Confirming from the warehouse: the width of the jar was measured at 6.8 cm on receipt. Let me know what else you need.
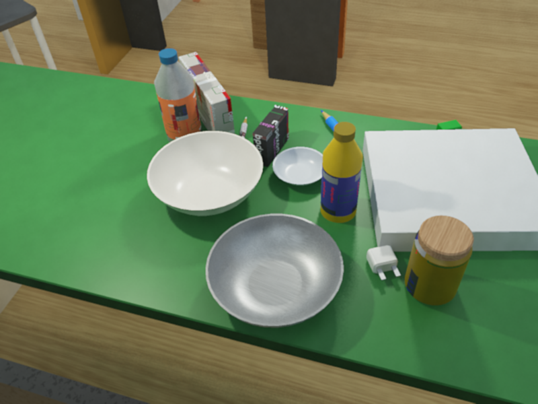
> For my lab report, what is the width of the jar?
Width-wise, the jar comes in at 6.8 cm.
